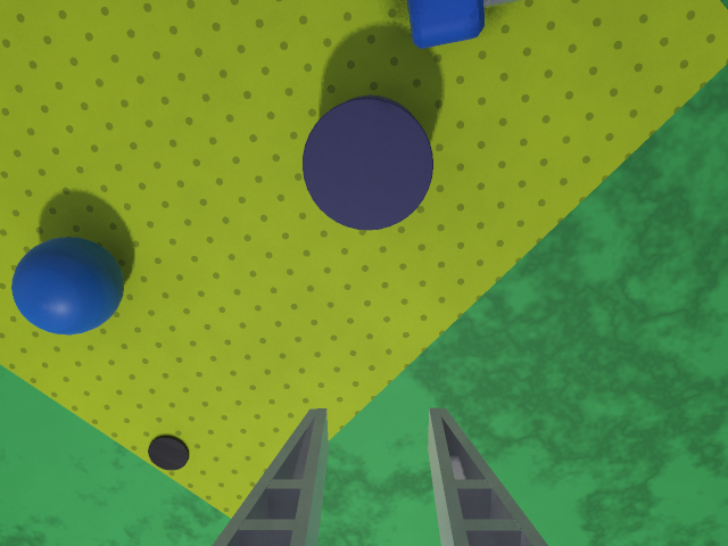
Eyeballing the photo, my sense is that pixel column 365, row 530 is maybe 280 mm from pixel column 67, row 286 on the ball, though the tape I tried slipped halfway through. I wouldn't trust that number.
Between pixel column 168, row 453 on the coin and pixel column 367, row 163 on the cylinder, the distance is 184 mm.
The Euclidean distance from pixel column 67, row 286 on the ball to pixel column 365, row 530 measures 192 mm.
